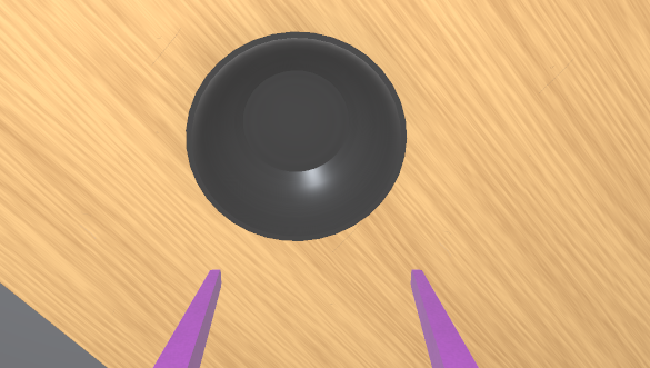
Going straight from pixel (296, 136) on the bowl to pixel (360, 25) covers 2.9 inches.
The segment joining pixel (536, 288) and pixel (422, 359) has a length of 3.6 inches.
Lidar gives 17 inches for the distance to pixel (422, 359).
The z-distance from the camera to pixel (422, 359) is 17 inches.
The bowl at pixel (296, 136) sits 13.9 inches from the camera.
